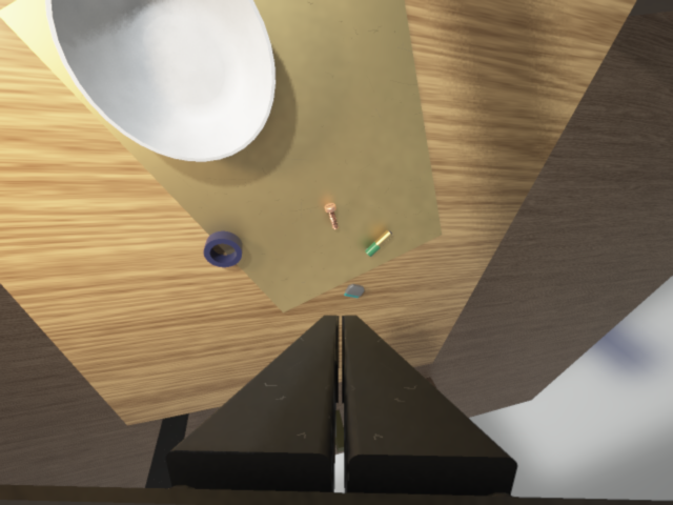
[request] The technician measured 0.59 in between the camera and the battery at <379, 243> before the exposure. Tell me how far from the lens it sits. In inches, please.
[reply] 0.59 in can't be right. It looks like about 16 in.
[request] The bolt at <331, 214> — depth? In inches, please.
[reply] 14 in
